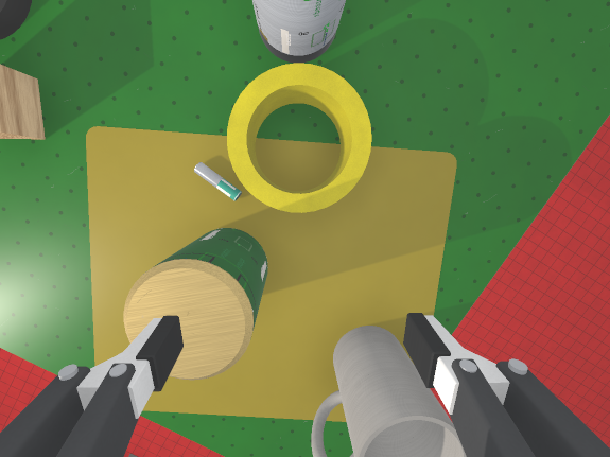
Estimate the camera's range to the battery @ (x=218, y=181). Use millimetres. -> The battery @ (x=218, y=181) sits about 240 mm away.
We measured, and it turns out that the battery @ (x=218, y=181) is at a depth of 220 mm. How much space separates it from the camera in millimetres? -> That's 220 mm.
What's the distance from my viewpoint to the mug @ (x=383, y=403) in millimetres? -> Depth: 174 mm.
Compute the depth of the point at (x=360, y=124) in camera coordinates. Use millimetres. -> The depth is 185 mm.
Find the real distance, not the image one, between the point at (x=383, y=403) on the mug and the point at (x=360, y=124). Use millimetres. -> It comes to 174 mm.
